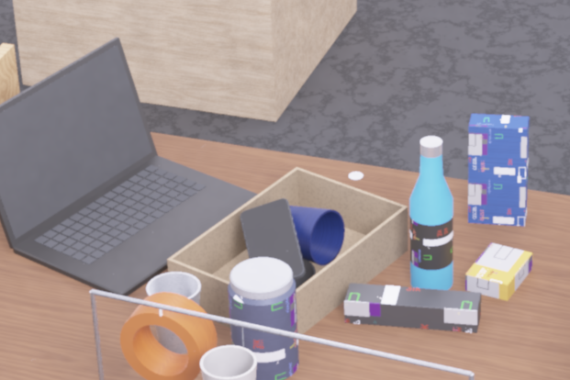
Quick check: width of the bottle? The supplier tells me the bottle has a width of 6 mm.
6 mm can't be right. It looks like about 6 centimeters.

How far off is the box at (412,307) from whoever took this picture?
Roughly 301 centimeters.

